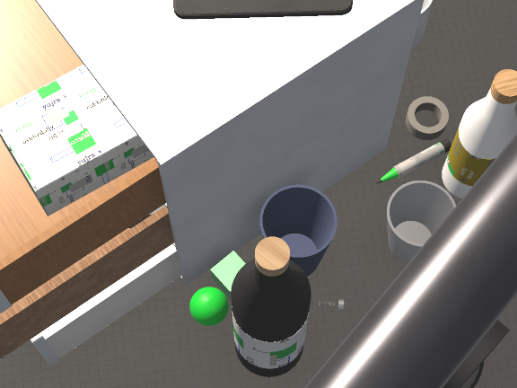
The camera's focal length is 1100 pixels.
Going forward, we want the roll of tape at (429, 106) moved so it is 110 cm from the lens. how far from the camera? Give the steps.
True size ≈ 4.8 cm
Opposite edges: (407, 111), (446, 124)
Size in the image = sqrt((446 - 407)^2 + (124 - 111)^2) = 41 px
Depth = focal length * true size / size in the image = 1100 * 4.8 / 41 = 128.8 cm
